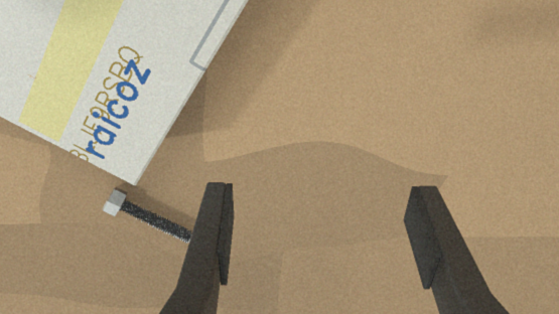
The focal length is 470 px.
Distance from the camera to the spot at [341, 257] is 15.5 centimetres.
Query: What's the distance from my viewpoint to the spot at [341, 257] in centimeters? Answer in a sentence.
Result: It's 15.5 cm away.
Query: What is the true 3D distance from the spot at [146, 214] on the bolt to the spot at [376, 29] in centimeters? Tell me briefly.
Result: Straight line: 8.5 cm.
